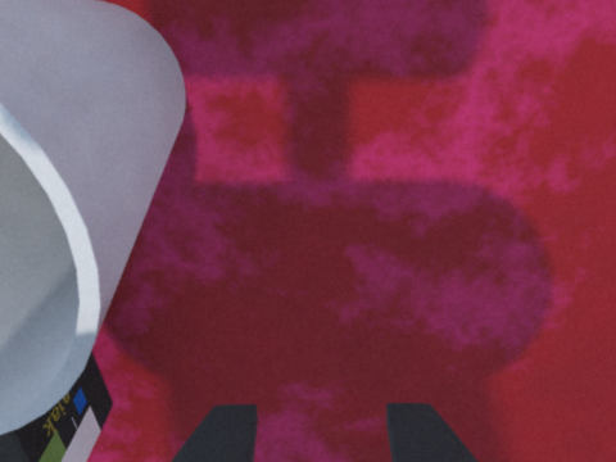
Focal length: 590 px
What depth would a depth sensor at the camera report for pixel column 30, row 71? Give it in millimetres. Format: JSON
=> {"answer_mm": 86}
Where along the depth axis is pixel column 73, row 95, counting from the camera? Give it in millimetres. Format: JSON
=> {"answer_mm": 93}
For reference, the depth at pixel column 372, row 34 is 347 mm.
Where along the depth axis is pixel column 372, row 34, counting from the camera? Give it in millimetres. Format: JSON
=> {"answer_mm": 347}
